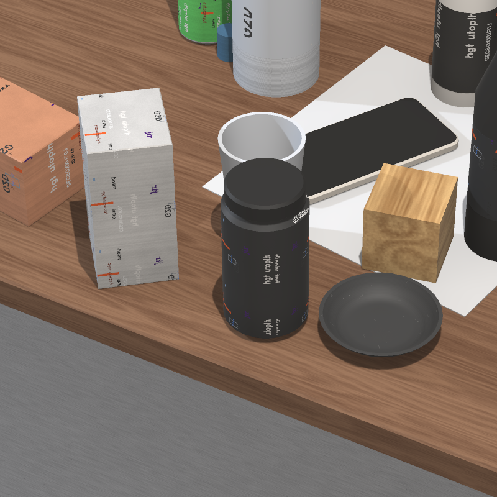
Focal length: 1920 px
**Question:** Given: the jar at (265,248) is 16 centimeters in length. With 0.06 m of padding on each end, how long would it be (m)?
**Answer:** 0.28 m.

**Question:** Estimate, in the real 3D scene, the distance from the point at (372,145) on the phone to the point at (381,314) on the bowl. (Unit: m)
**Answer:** 0.24 m.

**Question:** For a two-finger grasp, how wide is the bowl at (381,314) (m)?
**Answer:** 0.11 m.

